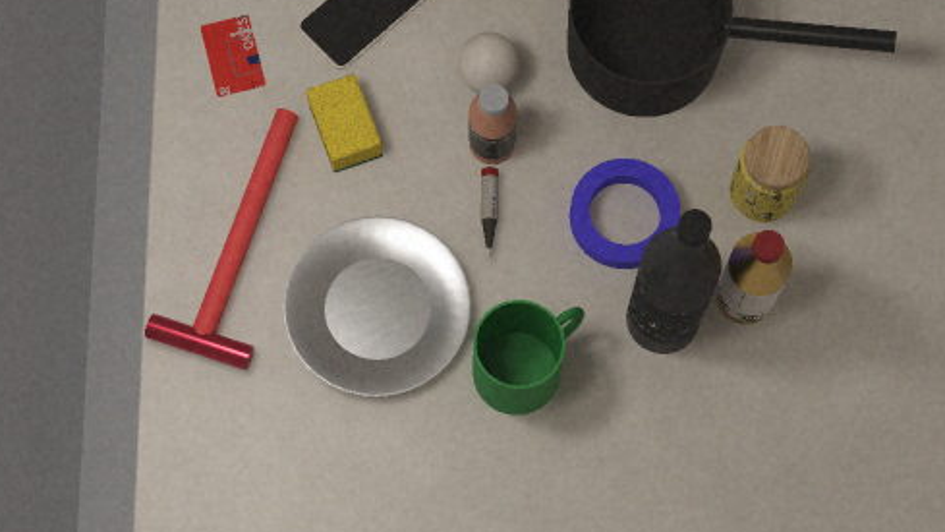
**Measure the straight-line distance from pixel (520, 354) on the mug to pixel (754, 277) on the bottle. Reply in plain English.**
It's about 0.26 m.

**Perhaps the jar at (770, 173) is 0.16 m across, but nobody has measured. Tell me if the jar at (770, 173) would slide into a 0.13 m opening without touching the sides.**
yes

